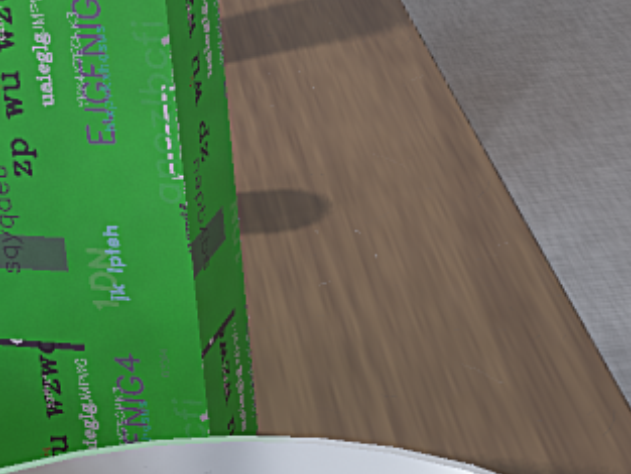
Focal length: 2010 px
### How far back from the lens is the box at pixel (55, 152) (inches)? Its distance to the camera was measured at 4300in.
4300in can't be right. It looks like about 21.5in.

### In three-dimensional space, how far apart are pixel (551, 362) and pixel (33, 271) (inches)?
6.8in

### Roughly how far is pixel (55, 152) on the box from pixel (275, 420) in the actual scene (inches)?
4.8in

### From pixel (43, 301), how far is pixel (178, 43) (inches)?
3.5in

